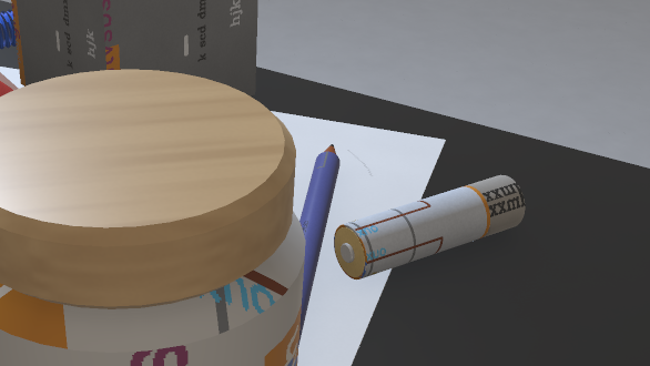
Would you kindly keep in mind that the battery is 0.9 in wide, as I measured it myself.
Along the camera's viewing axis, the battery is 17.7 in out.
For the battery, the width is 0.9 in.
